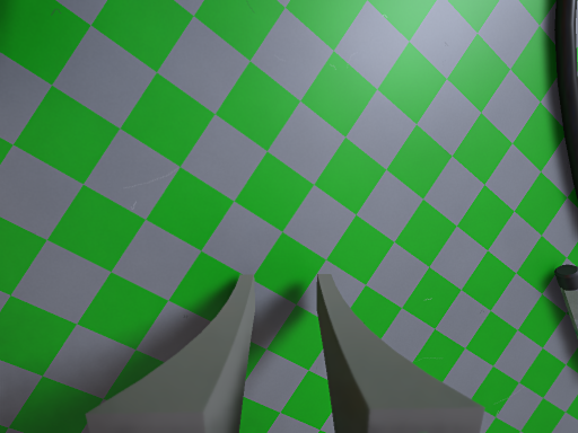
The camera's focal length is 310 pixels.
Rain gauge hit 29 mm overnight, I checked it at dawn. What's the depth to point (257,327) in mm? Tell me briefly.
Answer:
That's 122 mm.
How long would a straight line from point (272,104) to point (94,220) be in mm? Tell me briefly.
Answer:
Roughly 72 mm in a straight line.
